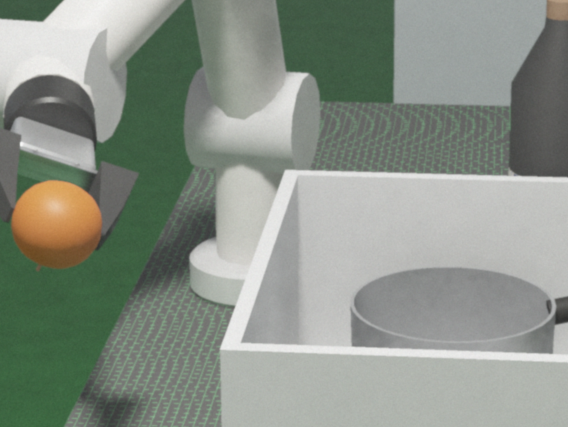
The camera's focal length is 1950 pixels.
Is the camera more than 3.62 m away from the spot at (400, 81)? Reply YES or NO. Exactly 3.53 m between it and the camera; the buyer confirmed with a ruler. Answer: NO
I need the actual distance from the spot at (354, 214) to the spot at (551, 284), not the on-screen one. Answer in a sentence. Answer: The direct distance between the spot at (354, 214) and the spot at (551, 284) works out to 0.18 m.
